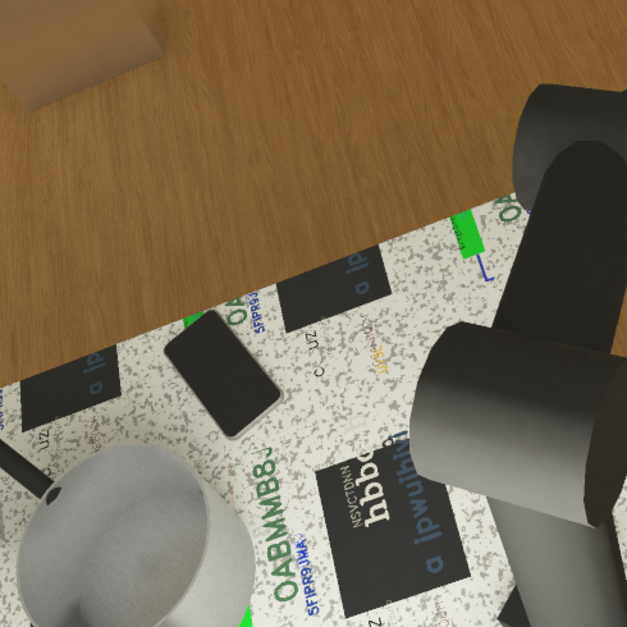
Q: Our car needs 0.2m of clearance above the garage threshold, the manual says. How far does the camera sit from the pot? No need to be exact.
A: 1.3m
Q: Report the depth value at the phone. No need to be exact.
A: 1.3m
